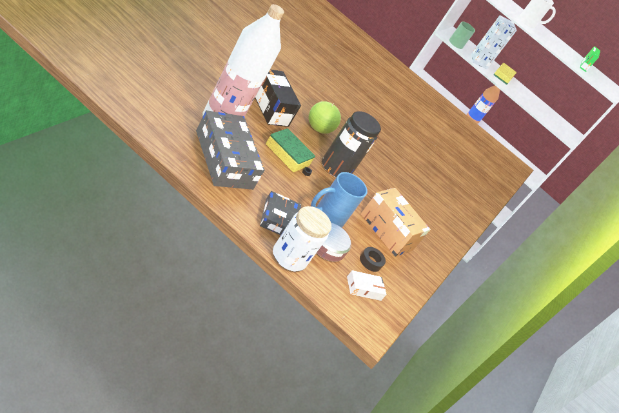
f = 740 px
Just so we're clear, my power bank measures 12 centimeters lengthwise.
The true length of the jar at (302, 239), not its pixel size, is 13 centimeters.
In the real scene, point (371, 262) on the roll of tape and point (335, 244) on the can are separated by 9 centimeters, point to point.
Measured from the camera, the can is 152 centimeters away.
